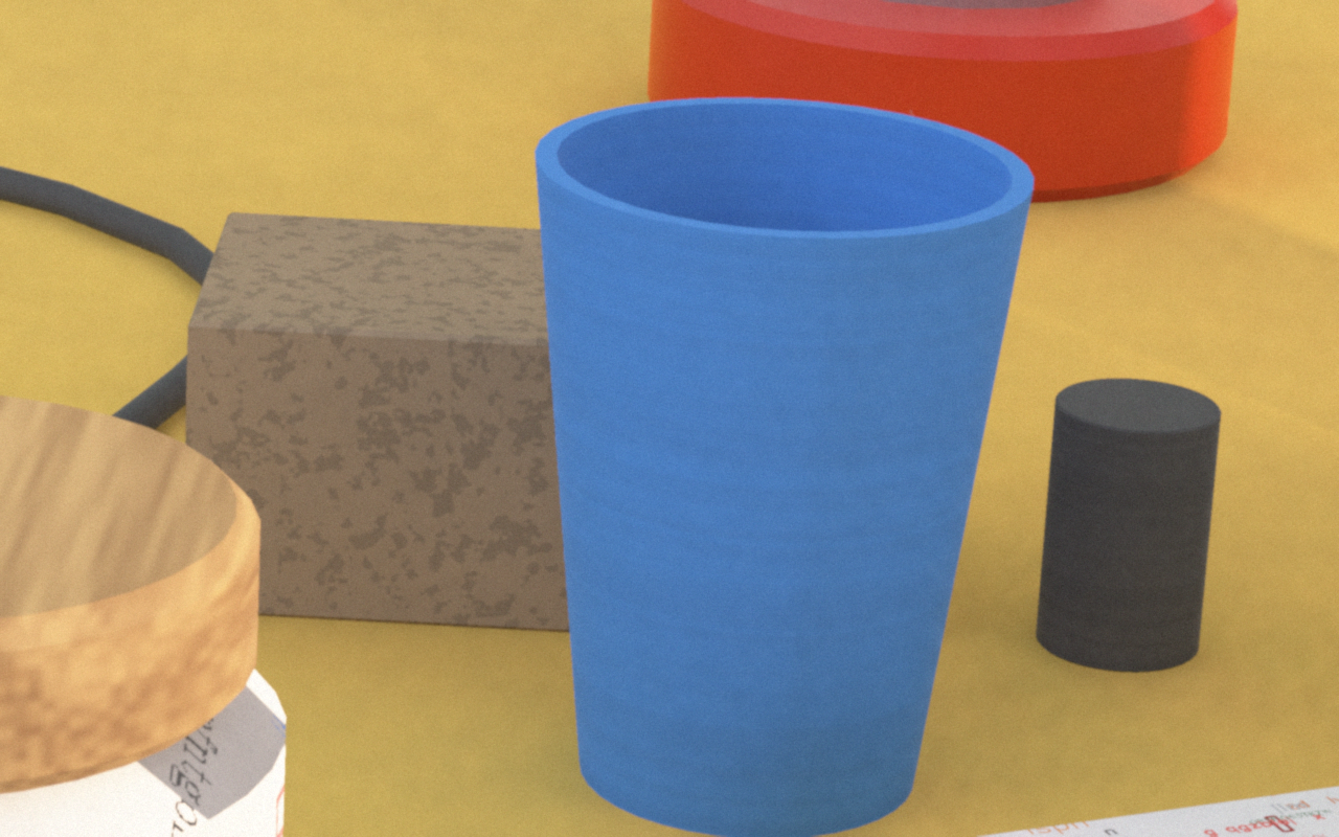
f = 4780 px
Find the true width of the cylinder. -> About 25 mm.
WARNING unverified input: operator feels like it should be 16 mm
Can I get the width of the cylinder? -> About 25 mm.
